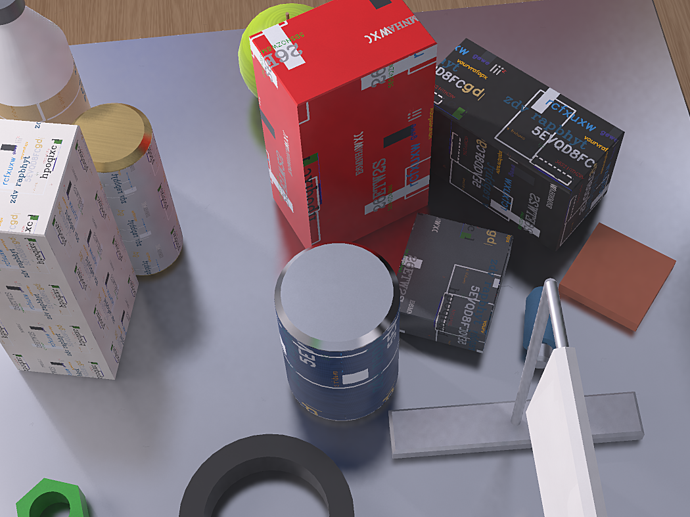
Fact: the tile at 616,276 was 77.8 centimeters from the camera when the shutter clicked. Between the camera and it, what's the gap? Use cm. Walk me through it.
Depth ≈ 77.8 cm, as given
There's nothing to calculate: the depth is 77.8 cm.
